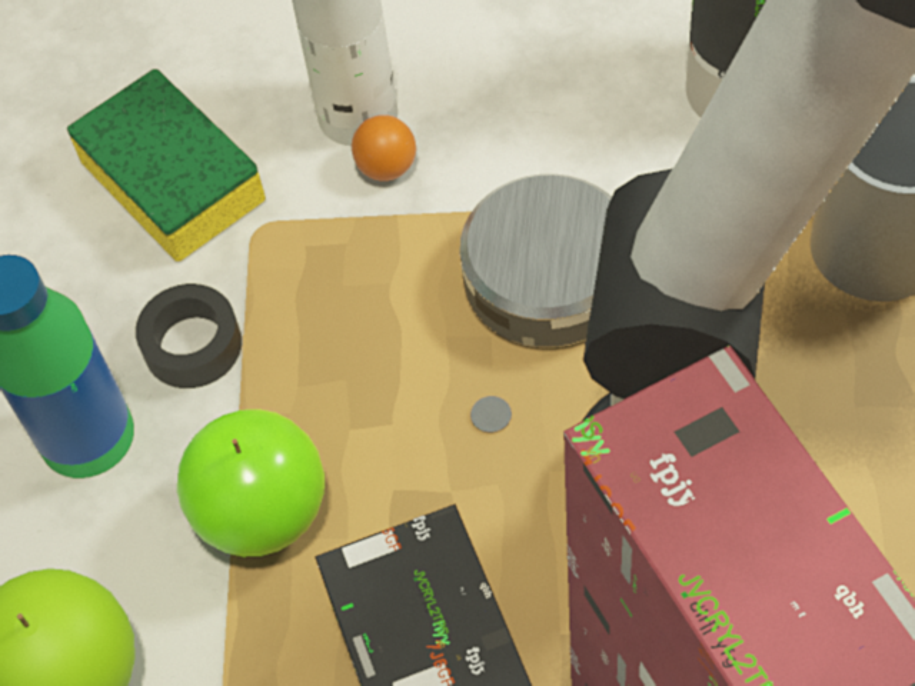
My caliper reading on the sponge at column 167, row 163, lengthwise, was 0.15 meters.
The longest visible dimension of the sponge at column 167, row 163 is 0.15 meters.
